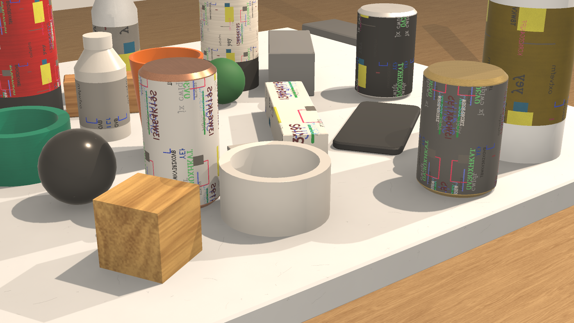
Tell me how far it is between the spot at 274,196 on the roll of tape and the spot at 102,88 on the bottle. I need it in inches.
11.3
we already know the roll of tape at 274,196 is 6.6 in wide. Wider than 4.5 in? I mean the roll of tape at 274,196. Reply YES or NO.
YES
